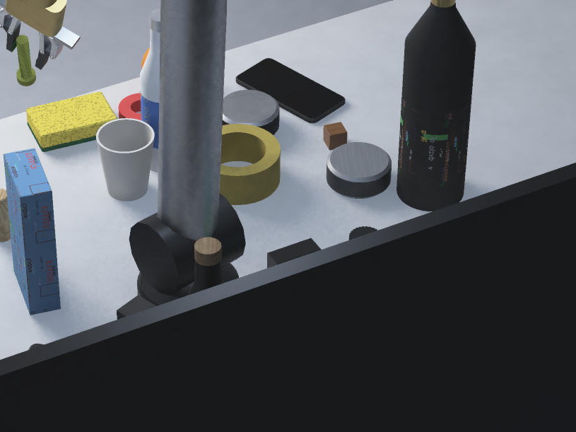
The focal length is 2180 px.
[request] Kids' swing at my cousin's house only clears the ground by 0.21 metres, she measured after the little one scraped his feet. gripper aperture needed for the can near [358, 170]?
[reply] 0.08 metres
